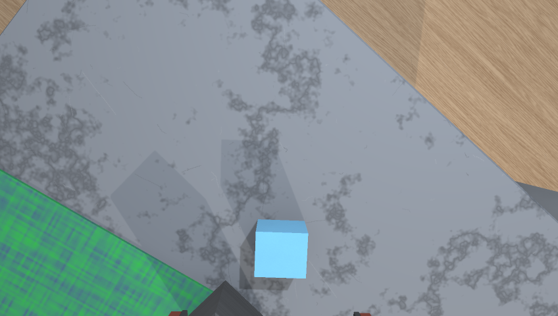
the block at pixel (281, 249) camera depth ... 8.8 inches
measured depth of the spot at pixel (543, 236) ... 10 inches
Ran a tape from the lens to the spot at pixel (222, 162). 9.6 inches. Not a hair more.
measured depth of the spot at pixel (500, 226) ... 9.9 inches
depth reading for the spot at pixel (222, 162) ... 9.6 inches
